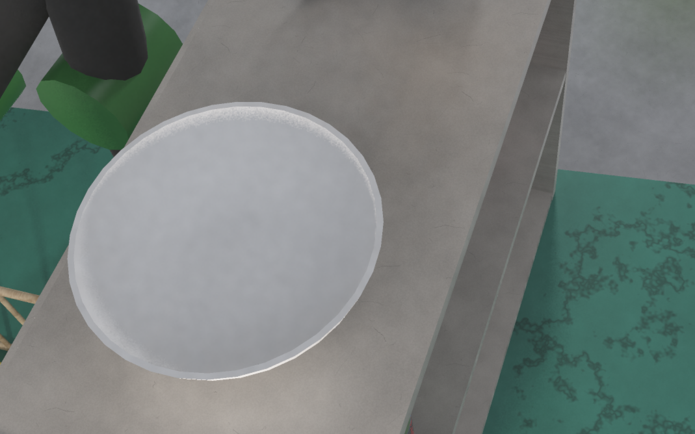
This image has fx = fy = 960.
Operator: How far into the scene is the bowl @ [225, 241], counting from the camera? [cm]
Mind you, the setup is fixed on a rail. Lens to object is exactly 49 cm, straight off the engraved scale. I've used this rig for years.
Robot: 49 cm.
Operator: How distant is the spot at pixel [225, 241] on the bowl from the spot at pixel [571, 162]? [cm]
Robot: ~145.2 cm.
